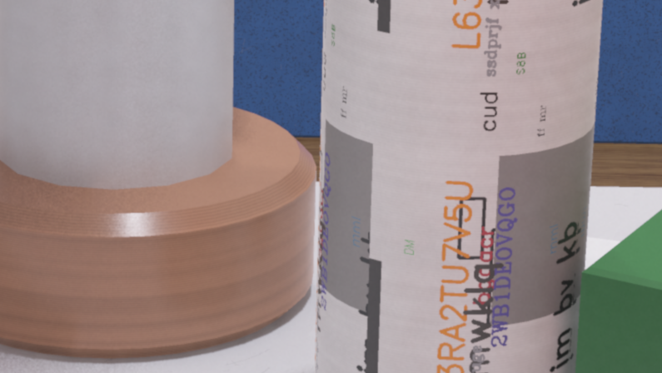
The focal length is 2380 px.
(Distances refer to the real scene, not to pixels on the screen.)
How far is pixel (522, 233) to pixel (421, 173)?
Around 2.3 centimeters, point to point.
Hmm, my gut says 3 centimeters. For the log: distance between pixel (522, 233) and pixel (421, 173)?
Roughly 2.3 centimeters in a straight line.
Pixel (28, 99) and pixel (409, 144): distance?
Somewhere around 13.6 centimeters.
